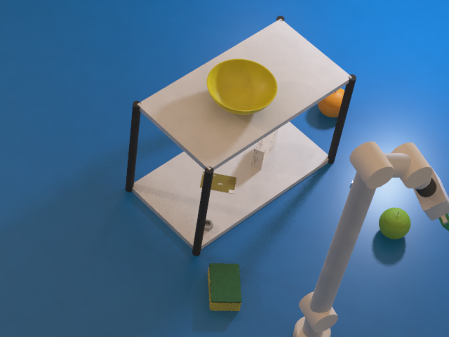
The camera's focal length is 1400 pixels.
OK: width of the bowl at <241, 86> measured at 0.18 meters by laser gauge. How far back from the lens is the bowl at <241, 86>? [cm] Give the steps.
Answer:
True size = 18.0 cm (as stated)
Edges: (208, 87), (277, 87)
Size in the image = 277 - 208 = 69 px
Distance = focal length * true size / size in the image = 1400 * 18.0 / 69 = 365.2 cm
